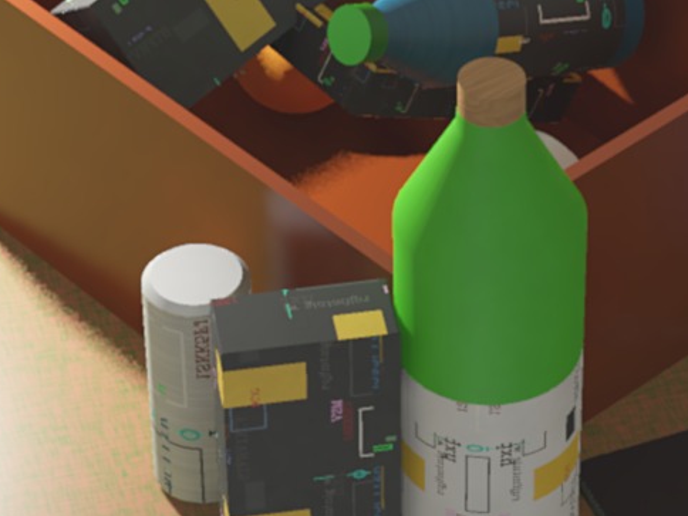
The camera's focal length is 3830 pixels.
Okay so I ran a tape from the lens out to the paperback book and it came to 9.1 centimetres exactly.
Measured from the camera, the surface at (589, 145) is 214 centimetres away.
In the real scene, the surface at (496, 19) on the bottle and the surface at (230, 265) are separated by 20 centimetres, point to point.
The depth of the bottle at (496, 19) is 194 centimetres.
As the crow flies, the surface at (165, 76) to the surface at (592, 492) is 30 centimetres.
